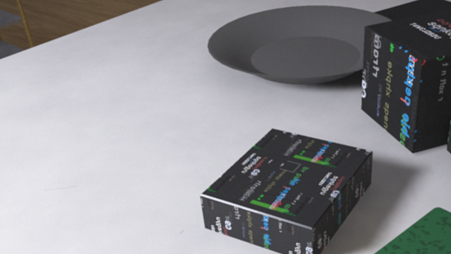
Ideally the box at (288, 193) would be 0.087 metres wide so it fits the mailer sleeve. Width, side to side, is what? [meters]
I'd put it at 0.083m.
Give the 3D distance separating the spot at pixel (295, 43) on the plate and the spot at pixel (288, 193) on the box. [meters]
About 0.302m, straight-line.
